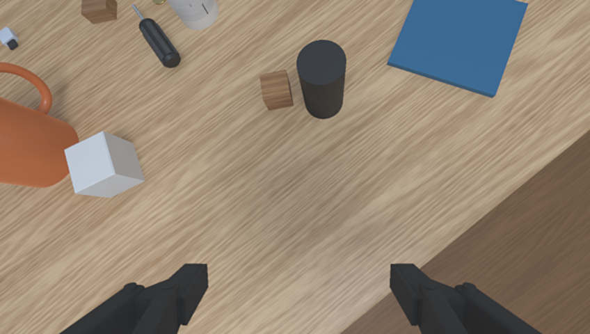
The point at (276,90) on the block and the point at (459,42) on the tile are 19.7 centimeters apart.
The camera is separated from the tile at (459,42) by 29.3 centimeters.
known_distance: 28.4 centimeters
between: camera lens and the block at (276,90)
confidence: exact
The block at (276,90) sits 28.4 centimeters from the camera.
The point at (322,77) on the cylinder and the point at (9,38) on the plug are 43.4 centimeters apart.
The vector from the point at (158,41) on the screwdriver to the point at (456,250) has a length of 114.3 centimeters.
